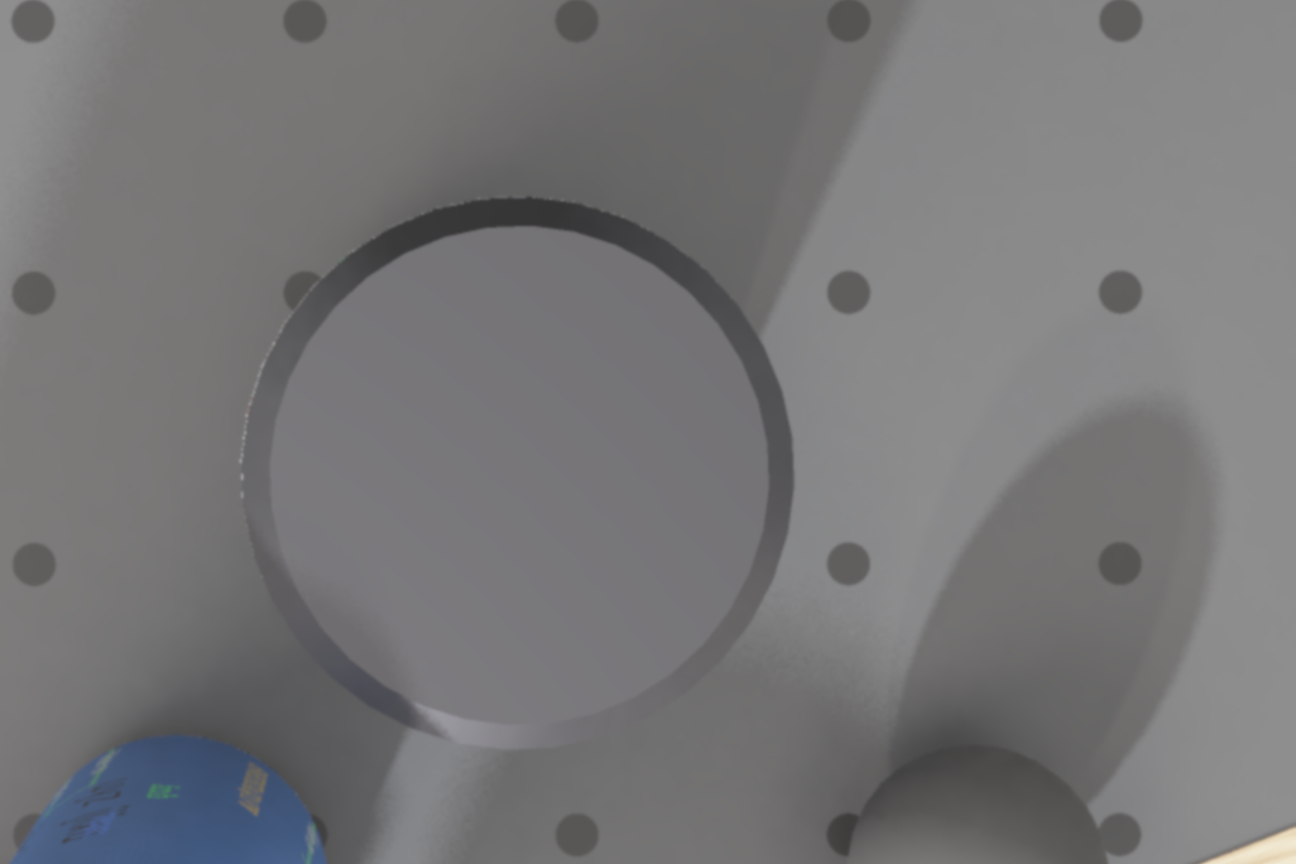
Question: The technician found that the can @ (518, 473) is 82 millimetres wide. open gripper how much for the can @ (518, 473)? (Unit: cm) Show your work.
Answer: Actual size ≈ 8.2 cm, as given
No estimate is needed, so the answer is 8.2 cm.
